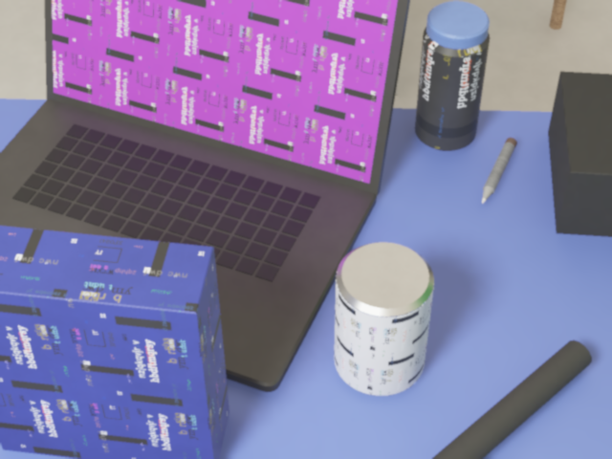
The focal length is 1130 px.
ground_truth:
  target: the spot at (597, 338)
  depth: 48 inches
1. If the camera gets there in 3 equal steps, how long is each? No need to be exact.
16 inches
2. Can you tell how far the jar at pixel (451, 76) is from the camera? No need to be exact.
about 52 inches
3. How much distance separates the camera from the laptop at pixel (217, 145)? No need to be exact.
about 55 inches
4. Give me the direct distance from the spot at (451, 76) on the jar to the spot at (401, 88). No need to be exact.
about 72 inches
